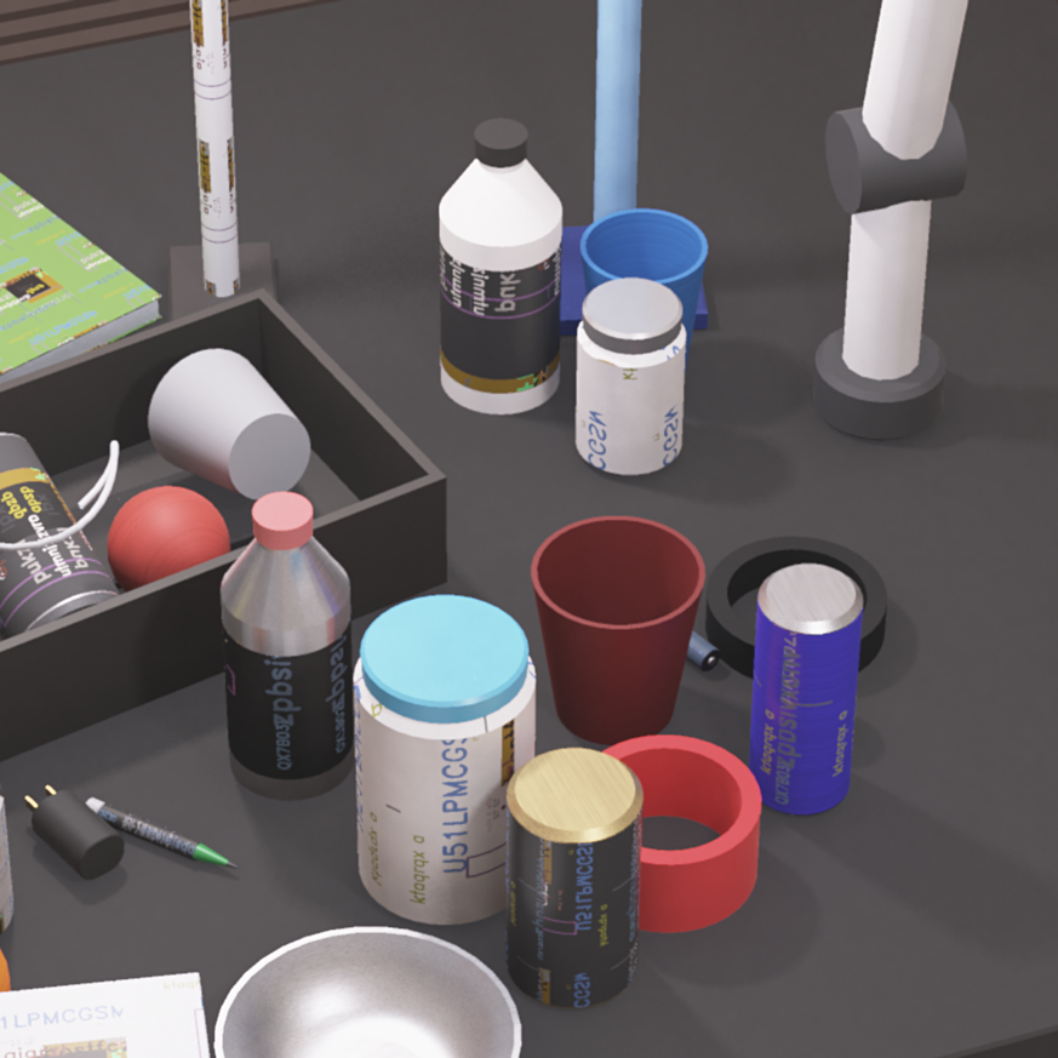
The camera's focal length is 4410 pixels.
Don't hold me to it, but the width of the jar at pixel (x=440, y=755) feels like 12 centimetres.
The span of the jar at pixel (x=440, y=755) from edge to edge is 9 centimetres.
